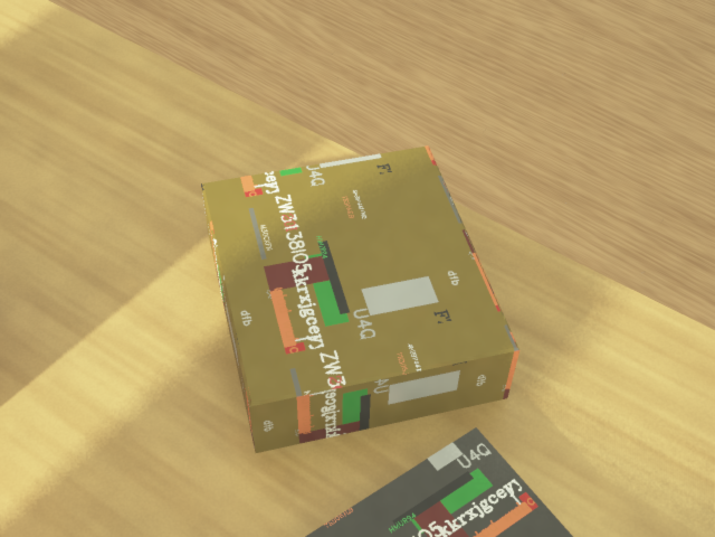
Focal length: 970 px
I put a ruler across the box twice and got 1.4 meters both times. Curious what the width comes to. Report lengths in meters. I think there's been a mix-up: it looks like 0.079 meters, not 1.4 meters.
